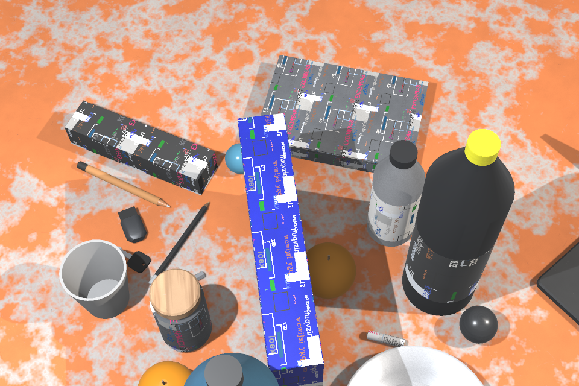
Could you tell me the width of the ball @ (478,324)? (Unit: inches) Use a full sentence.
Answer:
Edge to edge, the ball @ (478,324) spans 1.7 inches.
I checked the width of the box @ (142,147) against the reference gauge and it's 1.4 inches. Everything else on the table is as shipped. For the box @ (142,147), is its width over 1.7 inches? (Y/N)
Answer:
N
